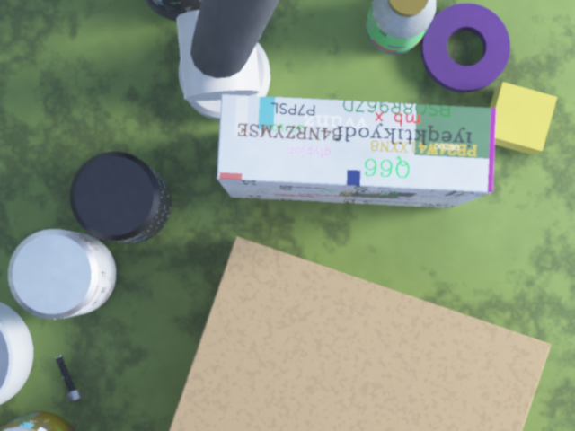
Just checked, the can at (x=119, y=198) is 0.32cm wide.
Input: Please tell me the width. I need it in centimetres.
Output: I think there's been a mix-up: it looks like 6.6cm, not 0.32cm.
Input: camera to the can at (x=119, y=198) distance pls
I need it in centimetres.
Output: 108.6cm
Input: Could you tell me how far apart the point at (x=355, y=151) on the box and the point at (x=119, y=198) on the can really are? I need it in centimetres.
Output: 21.2cm
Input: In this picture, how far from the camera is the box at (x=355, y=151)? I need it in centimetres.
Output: 95.7cm
